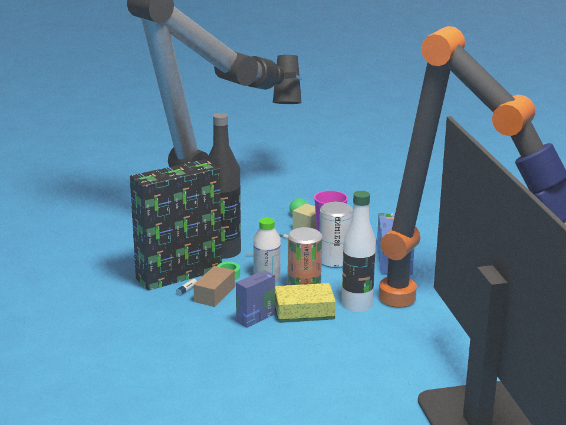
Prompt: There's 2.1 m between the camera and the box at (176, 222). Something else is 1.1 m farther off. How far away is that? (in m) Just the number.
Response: 3.2

